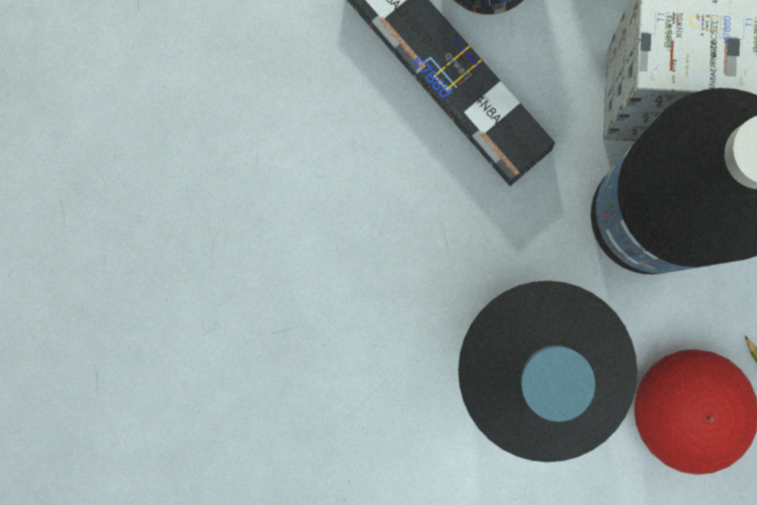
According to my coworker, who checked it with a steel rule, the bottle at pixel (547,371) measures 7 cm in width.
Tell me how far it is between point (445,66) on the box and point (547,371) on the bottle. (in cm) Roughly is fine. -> Approx. 28 cm.
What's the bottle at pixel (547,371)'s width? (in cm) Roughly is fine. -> 7 cm.
